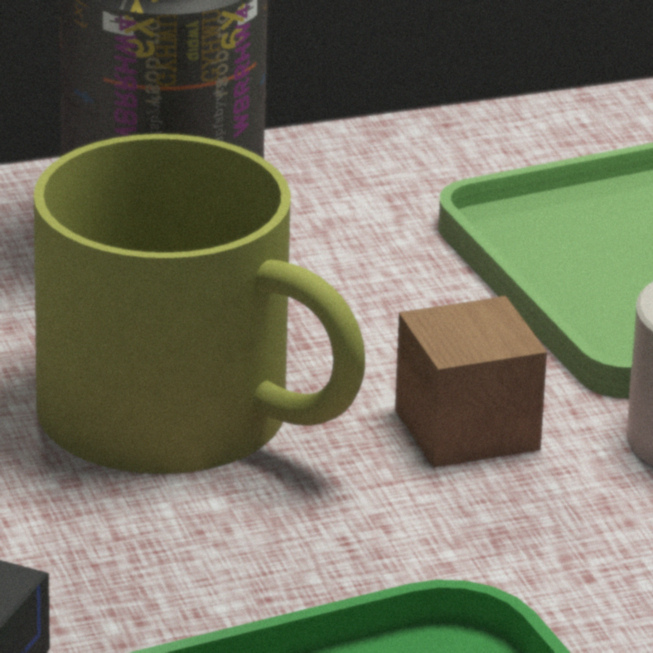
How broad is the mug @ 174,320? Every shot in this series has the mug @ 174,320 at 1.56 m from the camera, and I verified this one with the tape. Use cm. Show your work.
Depth = 156.0 cm (given)
Endpoints: (34, 305), (345, 301)
Size in the image = sqrt((345 - 34)^2 + (305 - 301)^2) = 311 px
Focal length ≈ 4040 px
True size = depth * size in the image / focal length = 156.0 * 311 / 4040 = 12.0 cm
